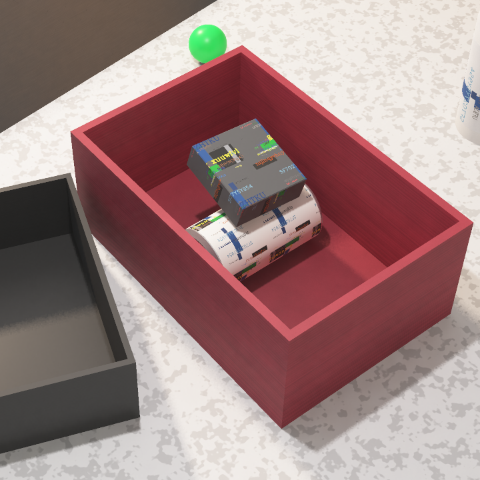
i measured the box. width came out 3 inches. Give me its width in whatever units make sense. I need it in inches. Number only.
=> 3
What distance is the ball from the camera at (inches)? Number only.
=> 48.6
